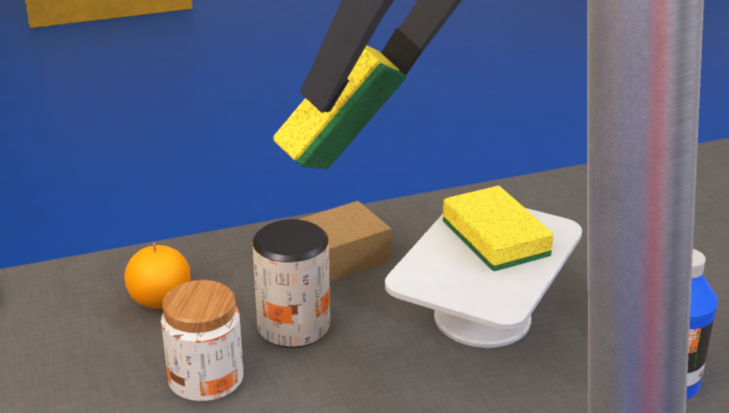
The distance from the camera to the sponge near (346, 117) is 76.4 cm.
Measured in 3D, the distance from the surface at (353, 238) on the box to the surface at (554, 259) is 22.4 cm.
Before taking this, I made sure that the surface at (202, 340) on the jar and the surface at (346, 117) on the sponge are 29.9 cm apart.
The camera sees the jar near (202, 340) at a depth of 96.2 cm.
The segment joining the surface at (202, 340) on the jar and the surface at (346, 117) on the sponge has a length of 29.9 cm.
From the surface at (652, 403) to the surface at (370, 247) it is 58.3 cm.
